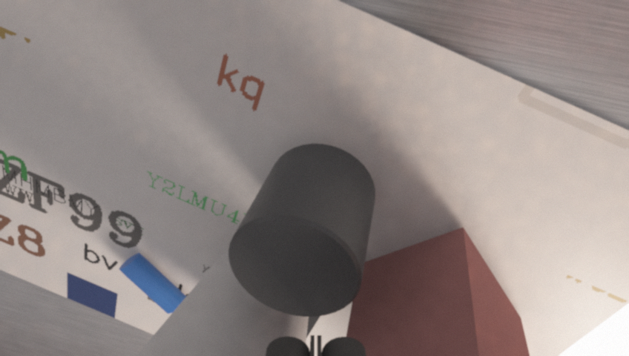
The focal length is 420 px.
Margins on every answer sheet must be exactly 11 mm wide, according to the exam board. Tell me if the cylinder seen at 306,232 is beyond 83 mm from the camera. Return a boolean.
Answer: true
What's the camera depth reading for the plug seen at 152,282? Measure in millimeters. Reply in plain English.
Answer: Measured from the camera, the plug seen at 152,282 is 232 mm away.
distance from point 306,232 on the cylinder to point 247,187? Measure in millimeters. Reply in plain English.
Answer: Going straight from point 306,232 on the cylinder to point 247,187 covers 68 mm.
